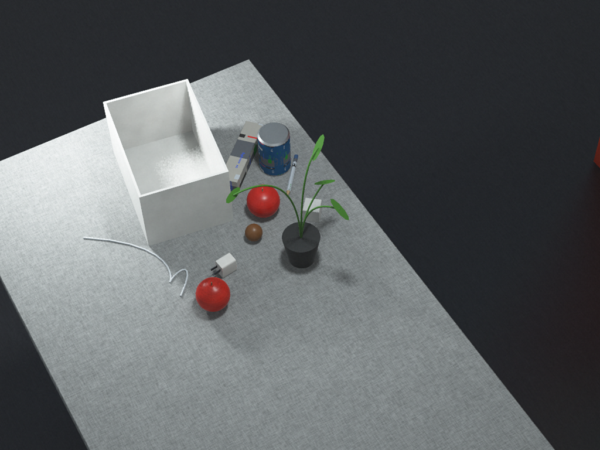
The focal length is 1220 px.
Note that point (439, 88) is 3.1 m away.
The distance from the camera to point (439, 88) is 3.1 m.
